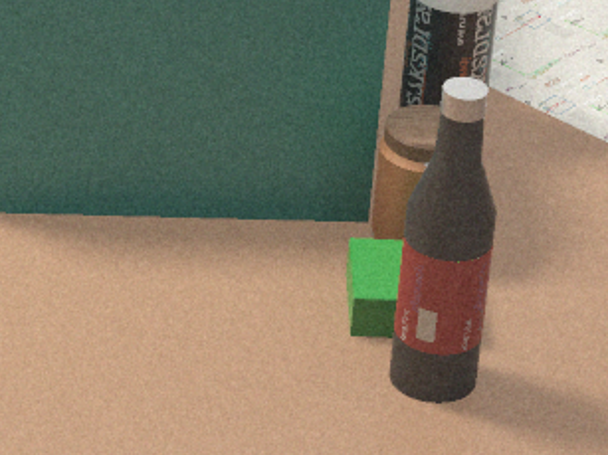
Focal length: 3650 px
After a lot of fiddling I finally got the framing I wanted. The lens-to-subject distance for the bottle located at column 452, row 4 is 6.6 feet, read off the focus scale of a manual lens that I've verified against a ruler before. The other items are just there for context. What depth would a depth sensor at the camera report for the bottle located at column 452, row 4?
6.6 feet

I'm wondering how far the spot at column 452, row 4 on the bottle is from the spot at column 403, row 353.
Approx. 0.8 feet

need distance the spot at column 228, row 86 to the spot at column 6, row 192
Approx. 0.4 feet

